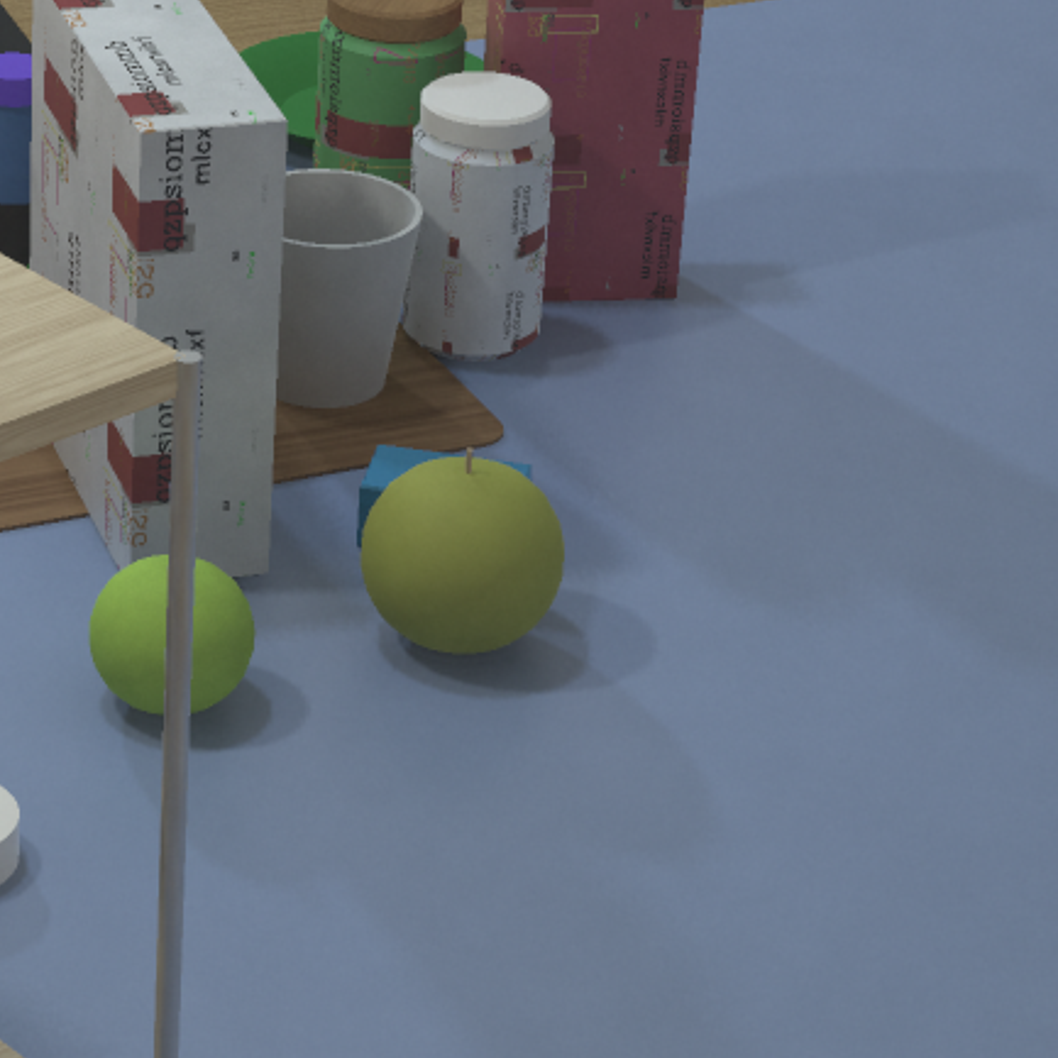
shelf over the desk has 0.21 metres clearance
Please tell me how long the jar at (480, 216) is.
Approximately 0.13 metres.
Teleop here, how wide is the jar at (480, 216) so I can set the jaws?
Approximately 0.06 metres.
